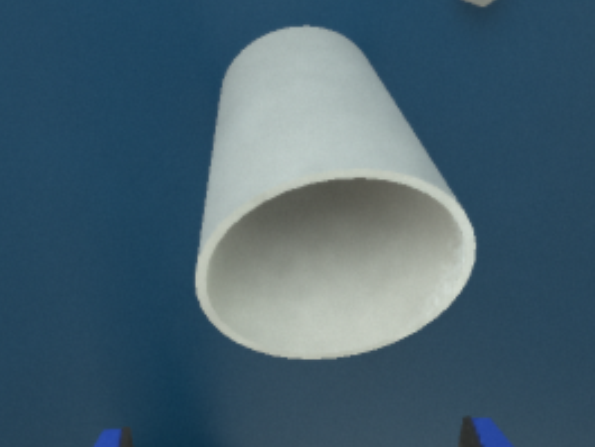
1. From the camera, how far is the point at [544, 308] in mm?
396mm
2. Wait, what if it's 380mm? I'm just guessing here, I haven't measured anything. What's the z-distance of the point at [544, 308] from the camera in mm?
396mm
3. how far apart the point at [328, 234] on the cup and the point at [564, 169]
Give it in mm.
118mm
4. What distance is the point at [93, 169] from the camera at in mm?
295mm
